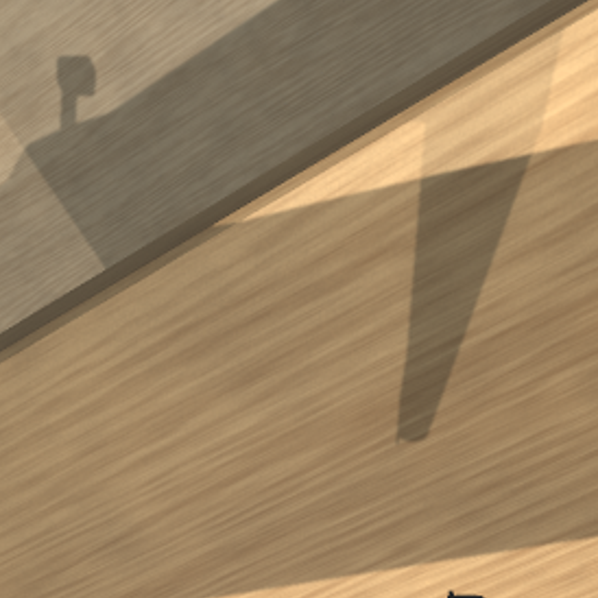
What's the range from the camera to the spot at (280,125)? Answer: 33.5in
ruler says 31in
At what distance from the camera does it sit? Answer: 31in
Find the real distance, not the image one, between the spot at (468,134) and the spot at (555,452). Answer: 3.1in
